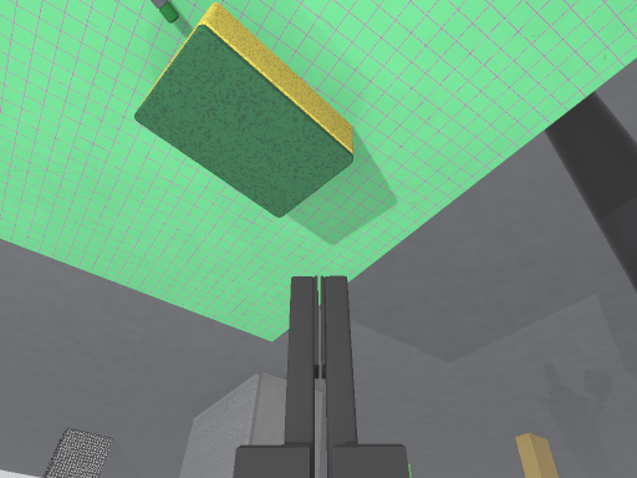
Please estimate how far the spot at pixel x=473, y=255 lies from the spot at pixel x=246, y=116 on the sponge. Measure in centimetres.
It's about 119.6 cm.
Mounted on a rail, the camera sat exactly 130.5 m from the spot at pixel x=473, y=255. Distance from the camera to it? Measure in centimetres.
It looks closer to 130.5 cm, so I'd double-check that 130.5 m.
